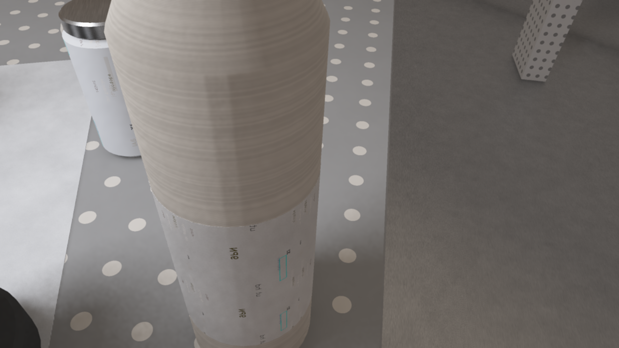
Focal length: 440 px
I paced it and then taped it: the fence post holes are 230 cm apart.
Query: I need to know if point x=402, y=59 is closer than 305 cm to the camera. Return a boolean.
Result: True
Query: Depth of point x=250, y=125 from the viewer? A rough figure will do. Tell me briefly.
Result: Somewhere near 16 cm.
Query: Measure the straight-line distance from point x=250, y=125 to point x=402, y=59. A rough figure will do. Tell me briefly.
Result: Around 243 cm.
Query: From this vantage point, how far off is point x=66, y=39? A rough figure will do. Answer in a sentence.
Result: It's 38 cm away.
